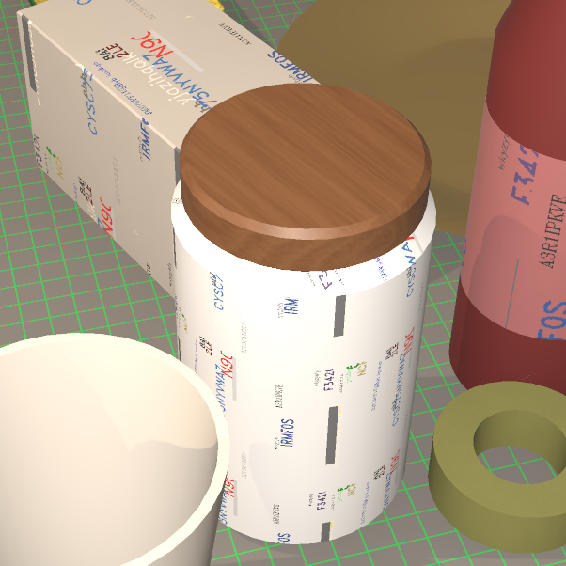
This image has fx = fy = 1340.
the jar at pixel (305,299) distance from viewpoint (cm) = 35
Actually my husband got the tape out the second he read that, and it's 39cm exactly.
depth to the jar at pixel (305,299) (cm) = 39
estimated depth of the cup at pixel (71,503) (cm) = 44
